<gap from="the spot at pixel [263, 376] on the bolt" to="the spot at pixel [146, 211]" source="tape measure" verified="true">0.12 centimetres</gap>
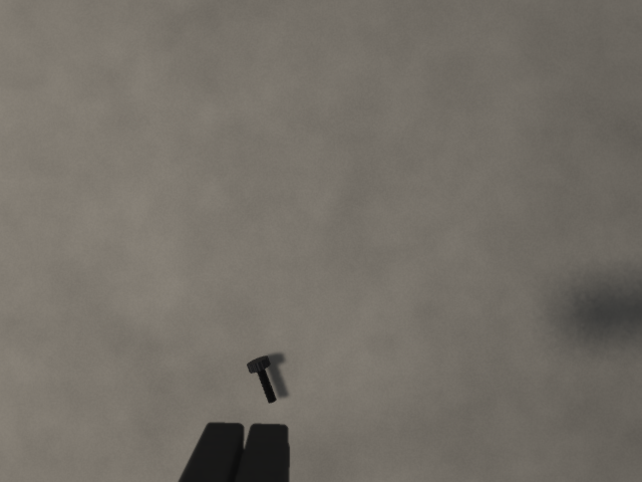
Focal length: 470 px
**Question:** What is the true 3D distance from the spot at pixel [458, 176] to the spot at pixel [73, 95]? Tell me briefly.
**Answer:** 17.2 centimetres

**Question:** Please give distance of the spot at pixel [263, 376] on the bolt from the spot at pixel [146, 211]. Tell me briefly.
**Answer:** 0.12 centimetres can't be right. It looks like about 8.7 centimetres.

